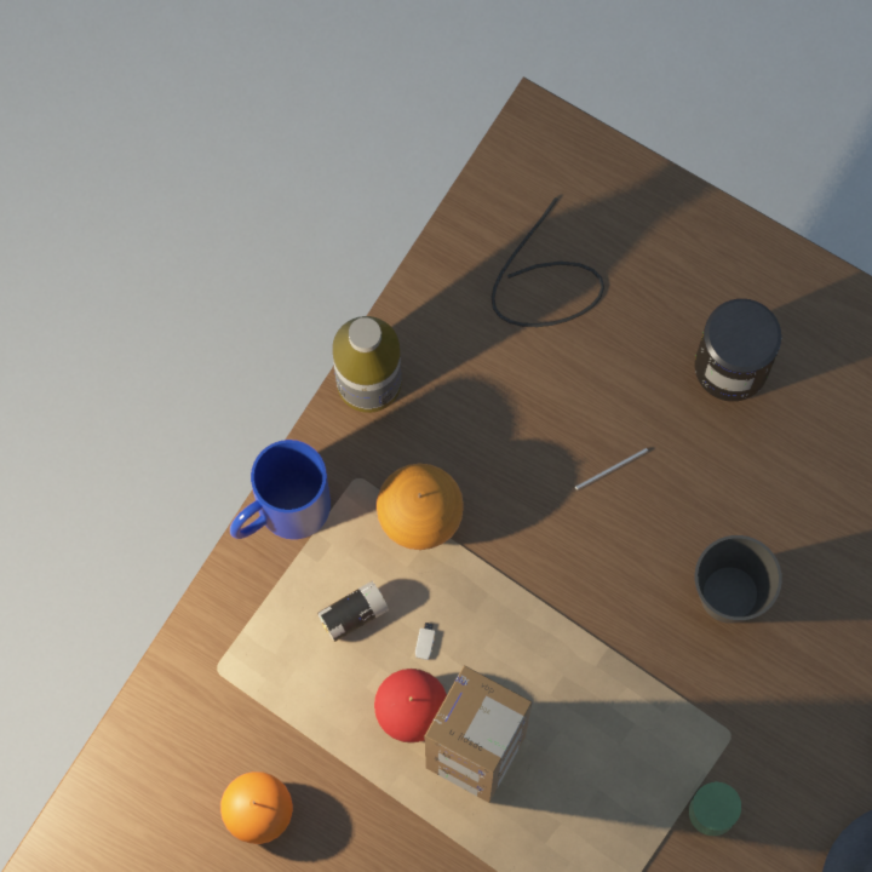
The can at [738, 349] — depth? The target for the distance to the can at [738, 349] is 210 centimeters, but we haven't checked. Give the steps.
True size ≈ 7.1 cm
Opposite edges: (702, 338), (773, 362)
Size in the image = √((773 − 702)² + (362 − 338)²) = 75 px
Focal length ≈ 2700 px
Depth = focal length × true size / size in the image = 2700 × 7.1 / 75 = 255.6 cm
